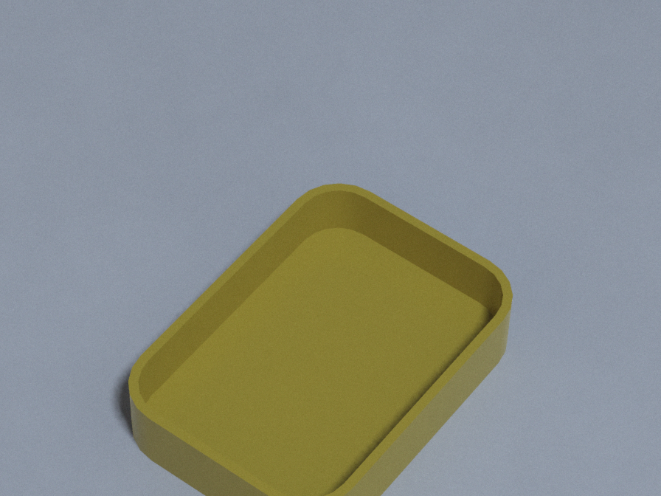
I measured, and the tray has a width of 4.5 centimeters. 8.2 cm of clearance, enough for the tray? Yes.
